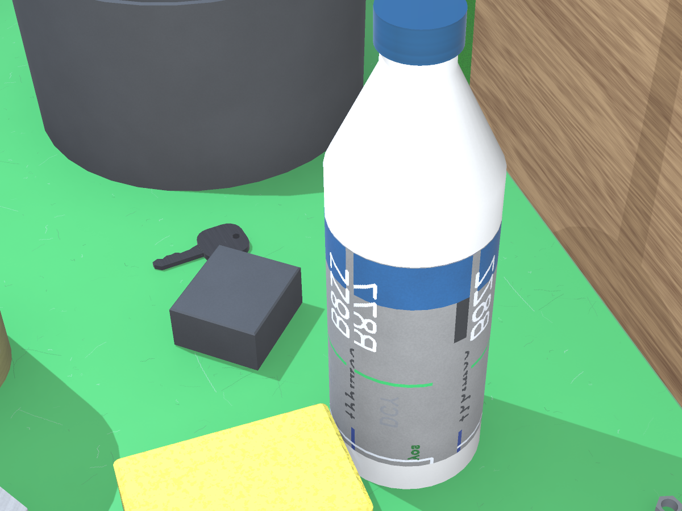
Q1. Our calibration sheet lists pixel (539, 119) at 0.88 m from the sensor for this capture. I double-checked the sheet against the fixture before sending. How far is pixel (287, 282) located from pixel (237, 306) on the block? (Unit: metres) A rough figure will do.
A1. 0.02 m

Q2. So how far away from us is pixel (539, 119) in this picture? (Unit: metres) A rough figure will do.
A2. 0.88 m

